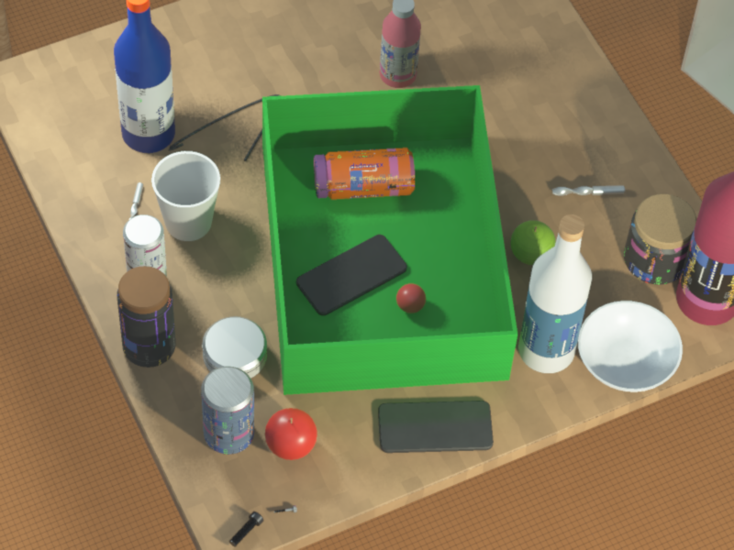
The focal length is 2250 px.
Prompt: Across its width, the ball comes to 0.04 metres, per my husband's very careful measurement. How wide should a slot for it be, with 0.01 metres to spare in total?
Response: Going by the figure you gave, it's 0.05 metres.

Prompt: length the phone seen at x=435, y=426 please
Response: 0.15 metres end to end.

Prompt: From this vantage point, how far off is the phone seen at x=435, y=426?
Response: 2.99 metres from the camera.

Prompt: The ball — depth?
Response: It's 3.06 metres away.

